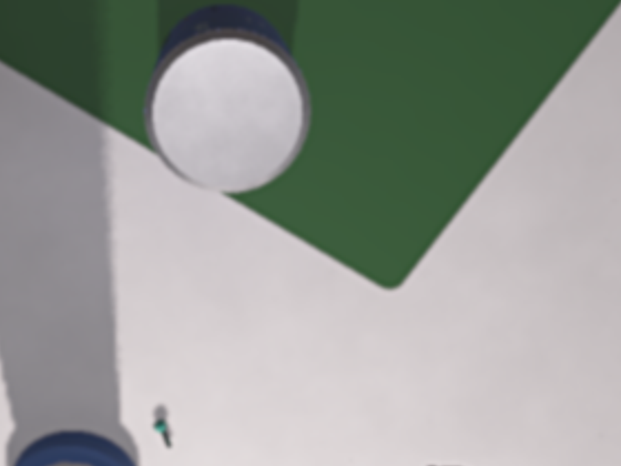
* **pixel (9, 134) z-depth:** 0.468 meters
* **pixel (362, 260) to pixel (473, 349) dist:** 0.098 meters
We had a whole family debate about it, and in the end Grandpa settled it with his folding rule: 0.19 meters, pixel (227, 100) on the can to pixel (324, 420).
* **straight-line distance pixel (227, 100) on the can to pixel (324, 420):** 0.19 meters
